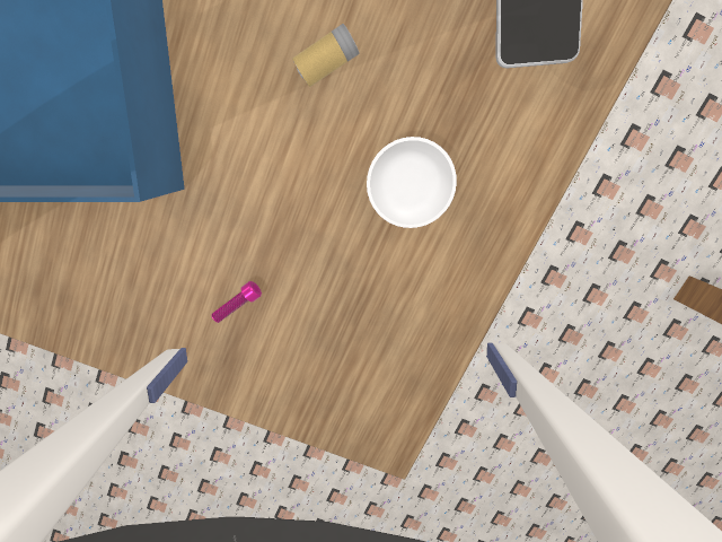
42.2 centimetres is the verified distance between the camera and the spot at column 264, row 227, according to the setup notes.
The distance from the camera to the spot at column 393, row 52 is 37.7 centimetres.
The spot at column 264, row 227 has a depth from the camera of 42.2 centimetres.
